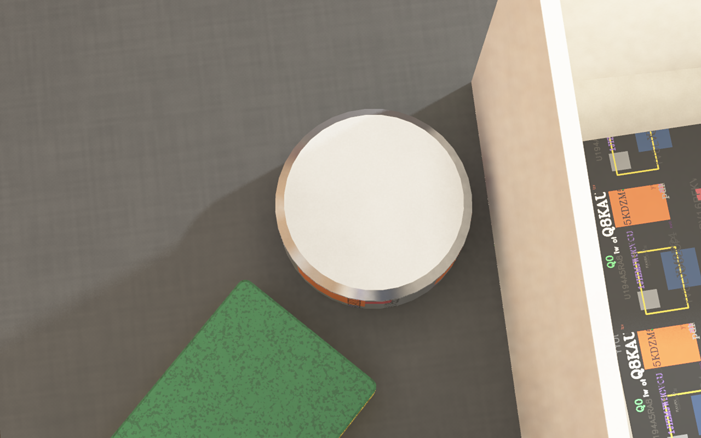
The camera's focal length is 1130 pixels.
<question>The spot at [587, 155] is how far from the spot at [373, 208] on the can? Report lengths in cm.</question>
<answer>10.1</answer>
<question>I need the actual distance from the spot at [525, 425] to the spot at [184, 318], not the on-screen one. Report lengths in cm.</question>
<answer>15.7</answer>
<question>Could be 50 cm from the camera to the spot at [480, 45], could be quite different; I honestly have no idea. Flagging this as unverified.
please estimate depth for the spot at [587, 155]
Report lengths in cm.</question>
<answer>50.3</answer>
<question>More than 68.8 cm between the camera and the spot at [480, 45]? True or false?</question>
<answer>False.</answer>
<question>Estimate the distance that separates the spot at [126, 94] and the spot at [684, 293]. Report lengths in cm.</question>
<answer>26.9</answer>
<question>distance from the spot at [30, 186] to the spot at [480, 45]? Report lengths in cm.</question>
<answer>22</answer>
